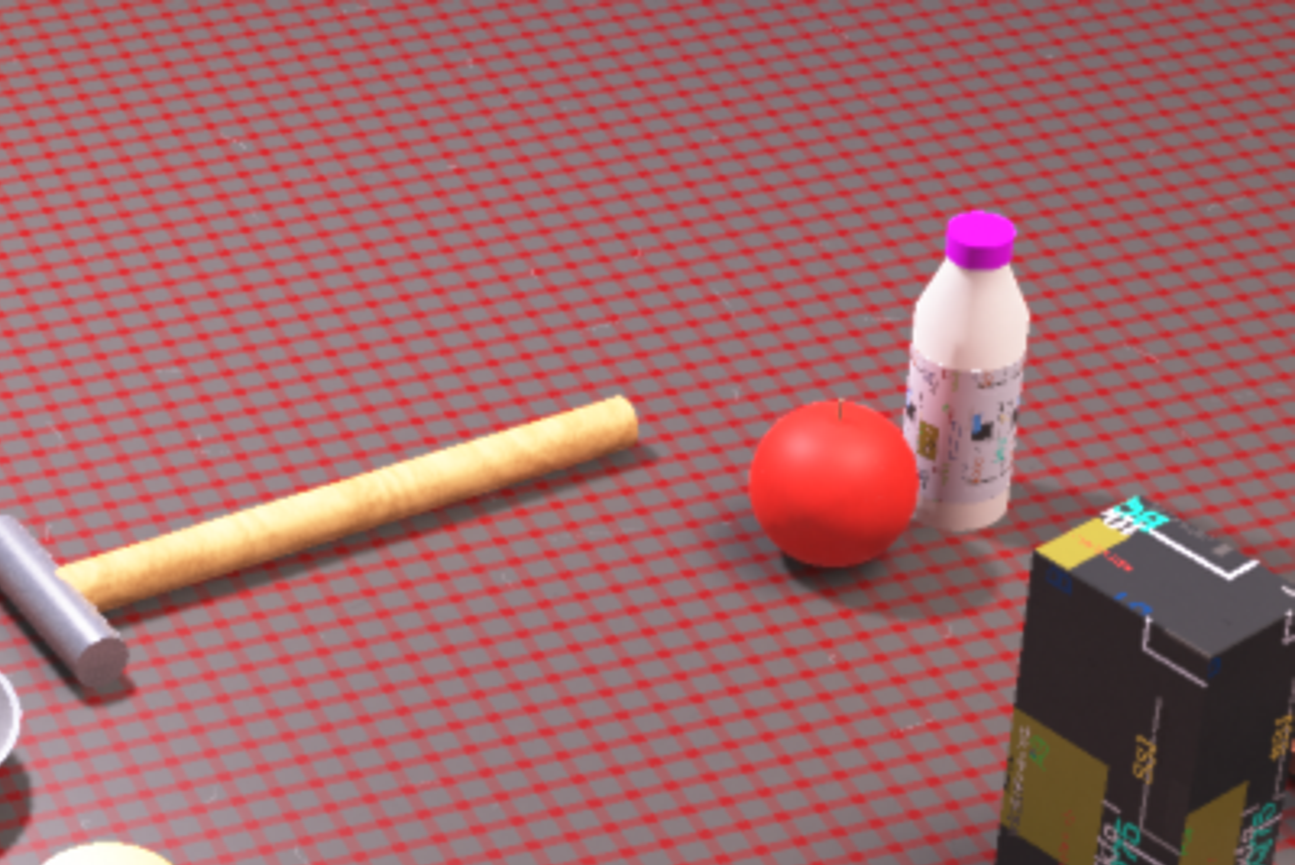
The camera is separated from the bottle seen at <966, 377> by 2.07 m.
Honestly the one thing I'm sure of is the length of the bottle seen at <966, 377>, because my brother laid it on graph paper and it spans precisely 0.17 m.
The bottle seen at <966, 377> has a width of 0.06 m.
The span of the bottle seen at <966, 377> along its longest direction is 0.17 m.
